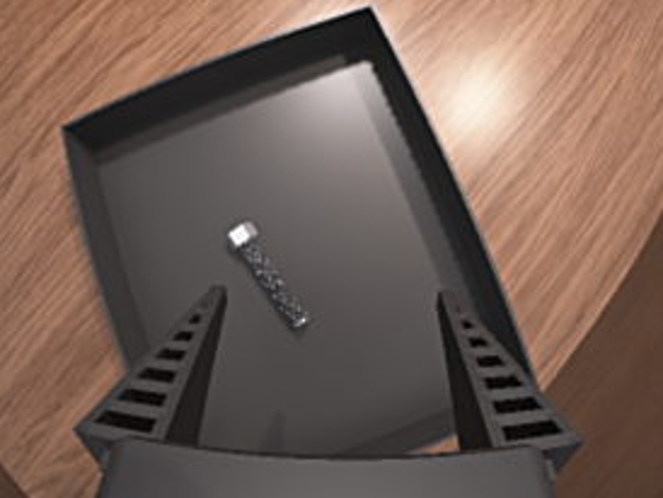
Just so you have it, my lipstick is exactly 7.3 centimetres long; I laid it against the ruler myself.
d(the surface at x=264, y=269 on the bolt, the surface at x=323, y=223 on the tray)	4.5 centimetres.
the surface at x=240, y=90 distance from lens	27.7 centimetres.
